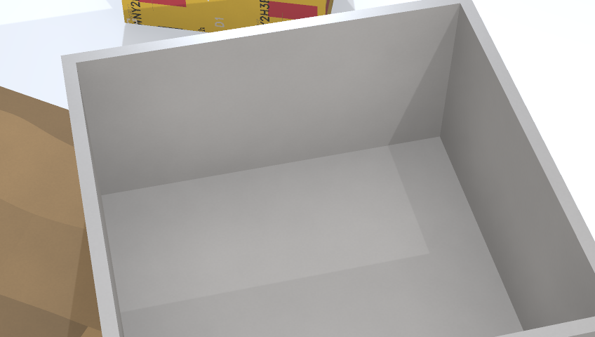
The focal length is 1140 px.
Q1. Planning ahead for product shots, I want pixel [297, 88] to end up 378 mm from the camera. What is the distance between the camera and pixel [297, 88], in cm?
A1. 41.4

